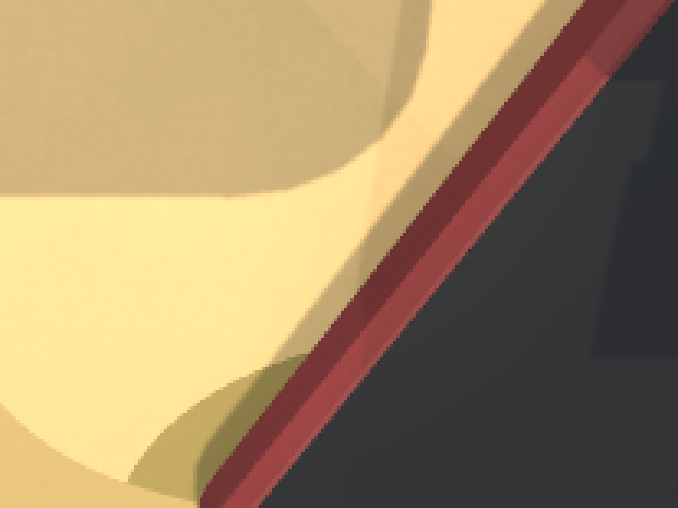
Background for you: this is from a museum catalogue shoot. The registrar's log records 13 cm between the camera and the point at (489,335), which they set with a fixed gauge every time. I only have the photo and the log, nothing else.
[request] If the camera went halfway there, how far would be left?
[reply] That comes to 6.5 cm.
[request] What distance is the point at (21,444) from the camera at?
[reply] Measured from the camera, the point at (21,444) is 14.5 cm away.
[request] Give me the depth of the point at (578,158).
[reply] Measured from the camera, the point at (578,158) is 11.9 cm away.
